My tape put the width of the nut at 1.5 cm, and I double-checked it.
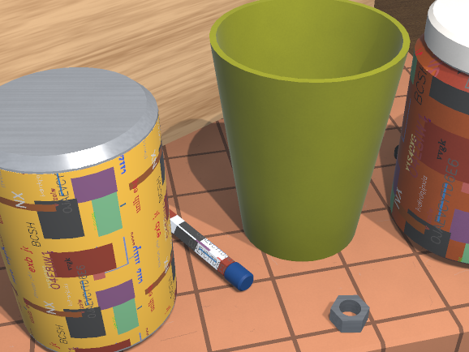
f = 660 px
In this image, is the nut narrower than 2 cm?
yes

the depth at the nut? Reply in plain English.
The distance between the lens and the nut is 27 cm.

